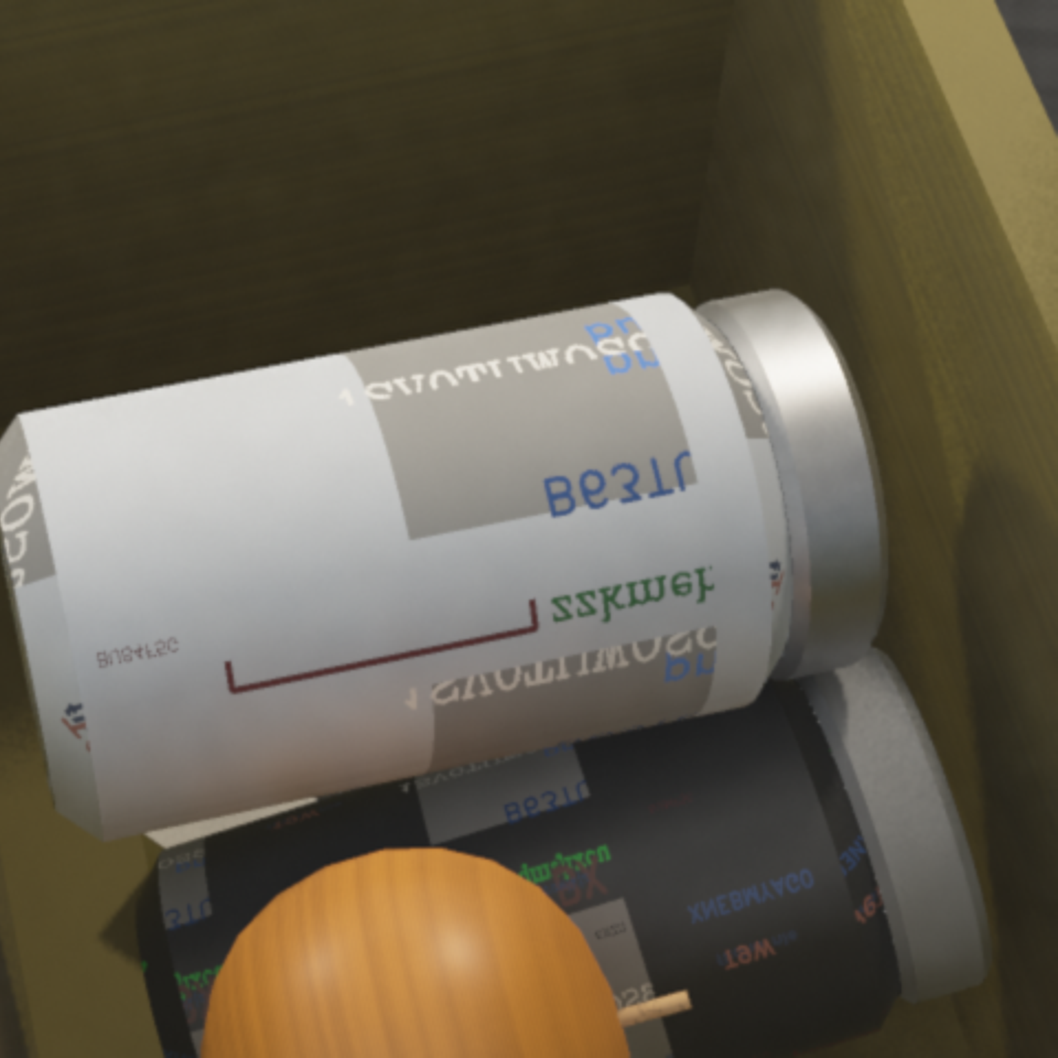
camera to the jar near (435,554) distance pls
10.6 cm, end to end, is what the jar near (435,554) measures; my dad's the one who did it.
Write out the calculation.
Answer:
Actual size = 10.6 cm (as stated)
Opposite edges: (18, 636), (876, 465)
Apparent size = sqrt((876 - 18)^2 + (636 - 465)^2) = 875 px
Focal length: about 2730 px
Depth = focal length * actual size / apparent size = 2730 * 10.6 / 875 = 33.1 cm
